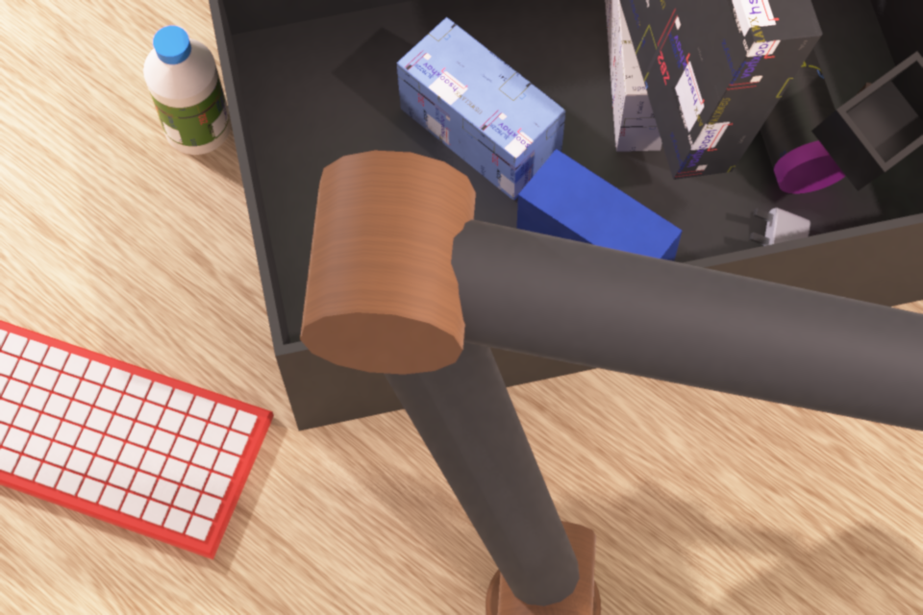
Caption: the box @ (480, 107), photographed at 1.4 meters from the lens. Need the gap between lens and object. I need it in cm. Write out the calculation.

Depth = 140.0 cm (your figure)
So the depth is 140.0 cm.
